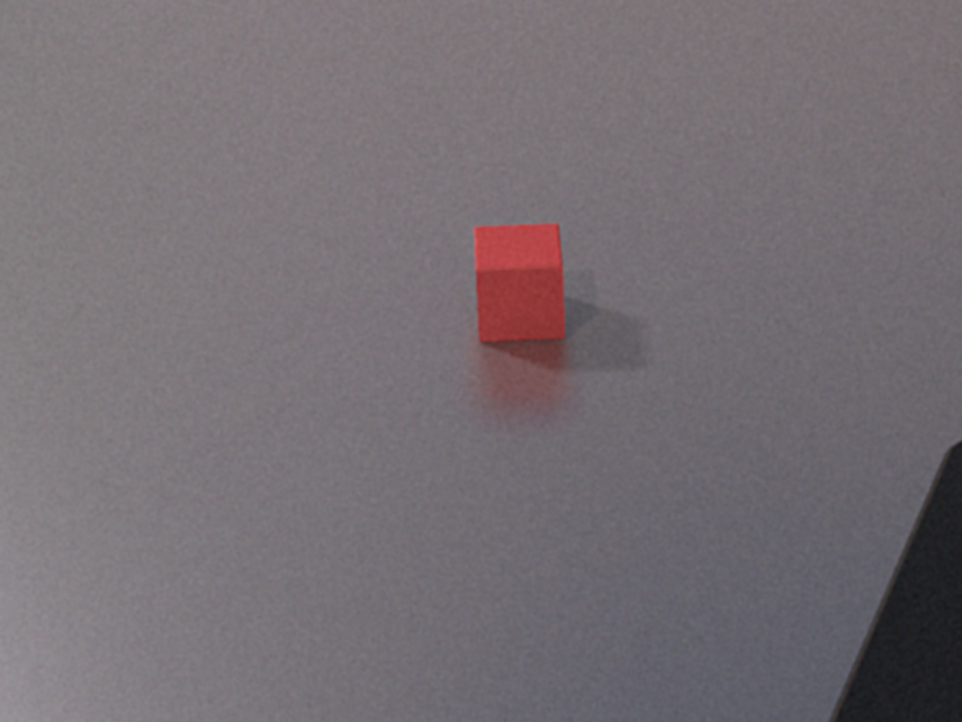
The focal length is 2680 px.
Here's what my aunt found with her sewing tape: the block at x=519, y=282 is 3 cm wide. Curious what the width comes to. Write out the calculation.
Real span ≈ 3.0 cm (given)
There's nothing to calculate: the width is 3.0 cm.
